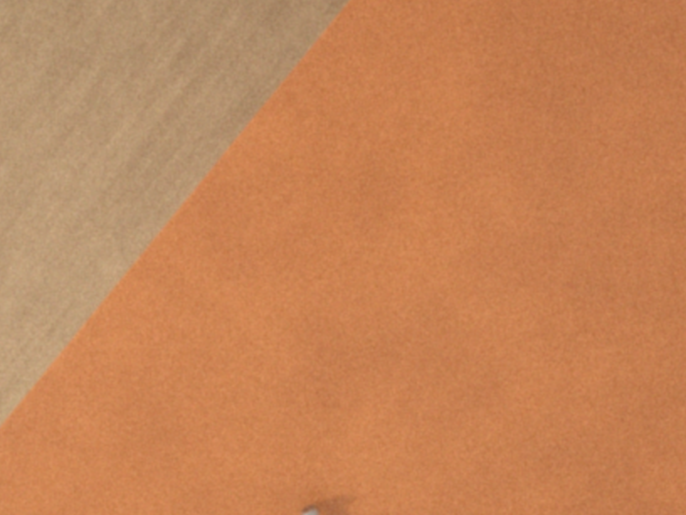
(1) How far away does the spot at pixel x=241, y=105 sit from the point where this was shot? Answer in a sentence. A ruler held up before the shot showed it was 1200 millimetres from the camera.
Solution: It's 1200 millimetres away.
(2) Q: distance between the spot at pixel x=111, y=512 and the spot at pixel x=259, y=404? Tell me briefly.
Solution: Straight line: 105 millimetres.
